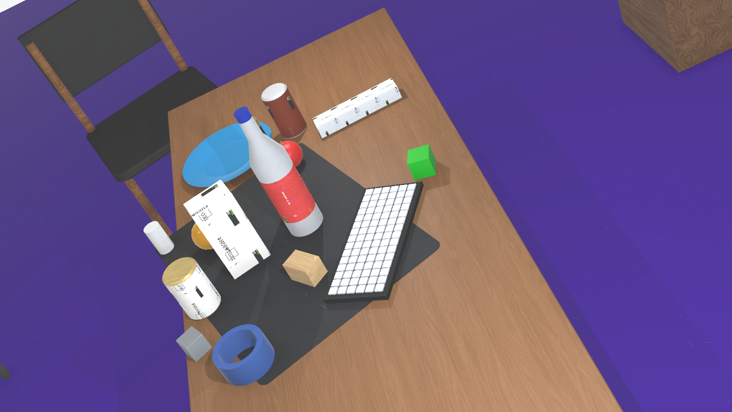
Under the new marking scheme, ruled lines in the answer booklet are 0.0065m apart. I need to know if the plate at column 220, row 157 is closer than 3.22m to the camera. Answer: Yep.
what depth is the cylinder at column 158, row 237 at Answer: Roughly 1.97m.
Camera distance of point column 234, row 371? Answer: Roughly 1.58m.
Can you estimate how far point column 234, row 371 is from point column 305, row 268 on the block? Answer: Roughly 0.24m.
